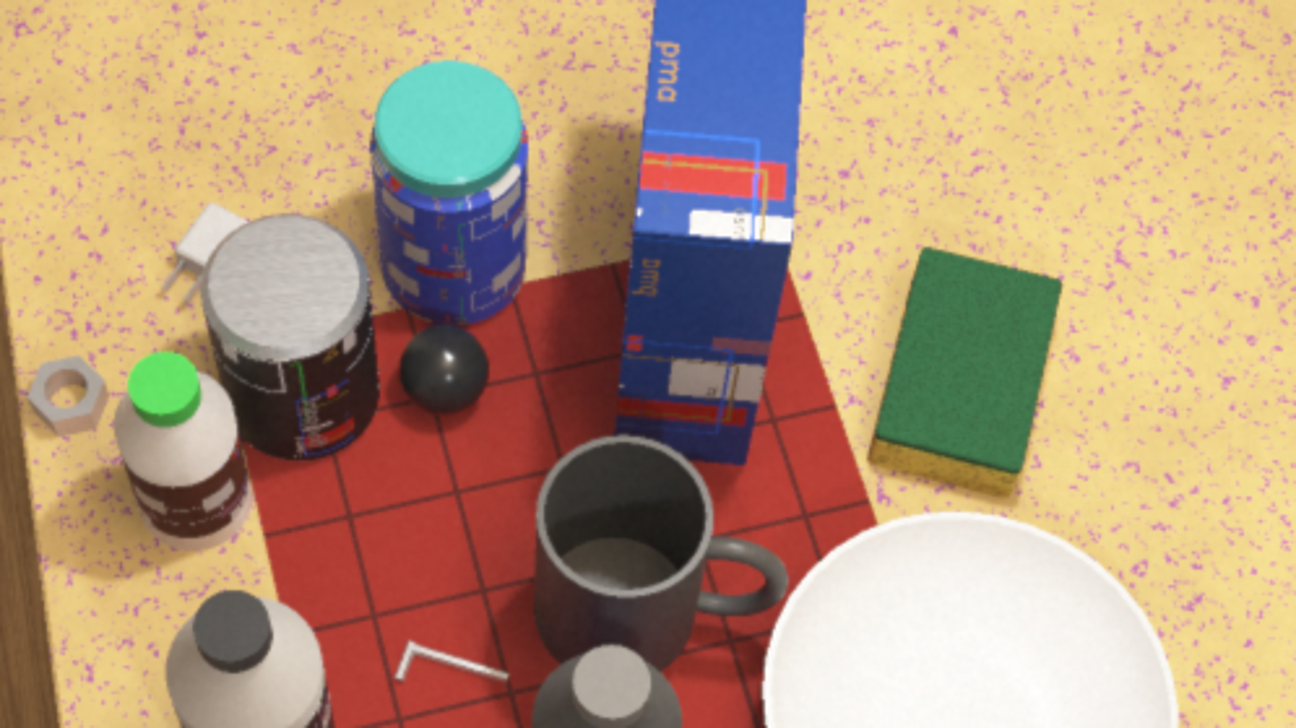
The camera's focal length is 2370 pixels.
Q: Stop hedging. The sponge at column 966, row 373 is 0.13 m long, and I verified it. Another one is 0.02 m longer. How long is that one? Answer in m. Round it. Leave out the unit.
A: 0.15
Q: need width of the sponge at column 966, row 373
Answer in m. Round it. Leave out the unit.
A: 0.08
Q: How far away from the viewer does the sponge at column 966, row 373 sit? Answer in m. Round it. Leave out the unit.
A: 1.29
